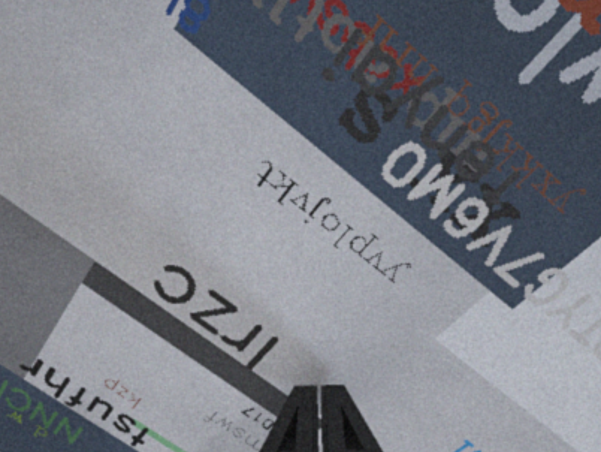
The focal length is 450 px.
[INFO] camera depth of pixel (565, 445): 9.9 cm.
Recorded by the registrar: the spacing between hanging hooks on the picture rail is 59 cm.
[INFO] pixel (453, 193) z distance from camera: 8.5 cm.
